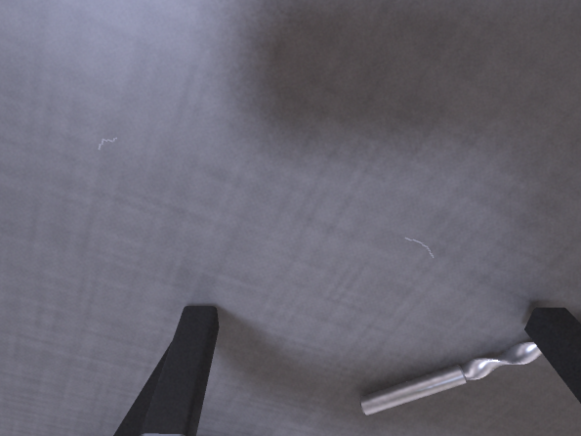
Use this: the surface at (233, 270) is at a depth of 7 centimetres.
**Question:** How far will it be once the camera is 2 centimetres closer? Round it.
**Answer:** It works out to 5 centimetres.

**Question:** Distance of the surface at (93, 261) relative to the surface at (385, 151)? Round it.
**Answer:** 6 centimetres

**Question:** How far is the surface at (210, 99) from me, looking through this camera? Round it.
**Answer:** 5 centimetres.

